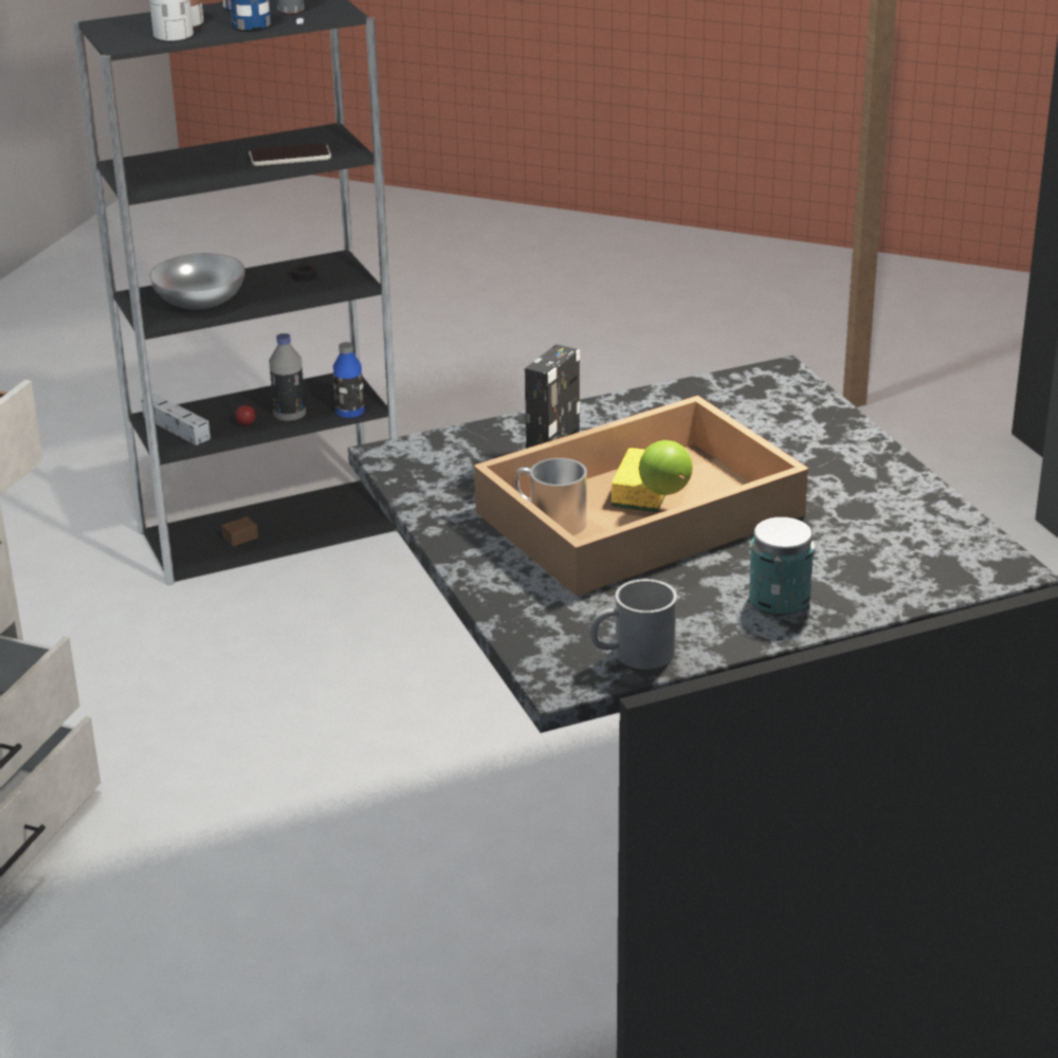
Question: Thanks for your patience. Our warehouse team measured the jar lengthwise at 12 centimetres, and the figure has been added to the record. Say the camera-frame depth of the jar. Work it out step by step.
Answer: True size ≈ 12.0 cm (your figure)
Edge pixels: (779, 614), (783, 518)
Size in pixels = sqrt((783 - 779)^2 + (614 - 518)^2) = 96 px
Focal length ≈ 2100 px
Distance from the camera = focal length * true size / size in pixels = 2100 * 12.0 / 96 = 262.5 cm
